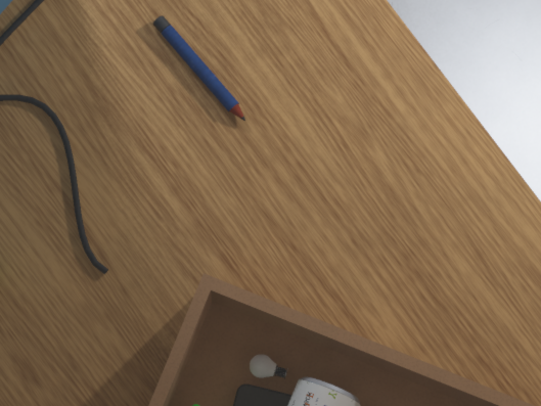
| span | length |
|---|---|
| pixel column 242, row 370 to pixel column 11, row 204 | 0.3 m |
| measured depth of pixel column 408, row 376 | 3.2 m |
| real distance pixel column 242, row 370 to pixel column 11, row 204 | 0.3 m |
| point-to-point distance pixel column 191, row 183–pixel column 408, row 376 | 0.3 m |
